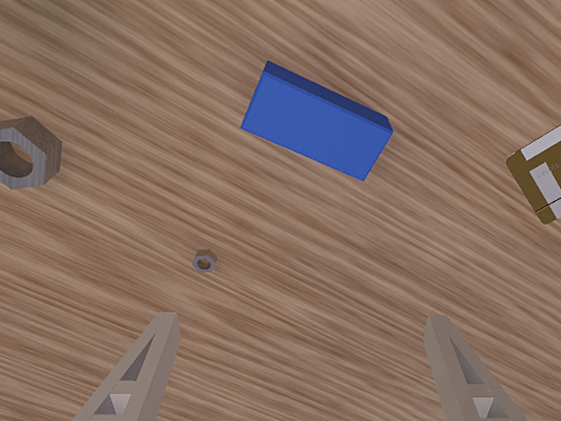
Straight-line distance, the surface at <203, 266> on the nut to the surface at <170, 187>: 55 mm.
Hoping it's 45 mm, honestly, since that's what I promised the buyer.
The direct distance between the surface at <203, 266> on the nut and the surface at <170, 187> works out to 55 mm.
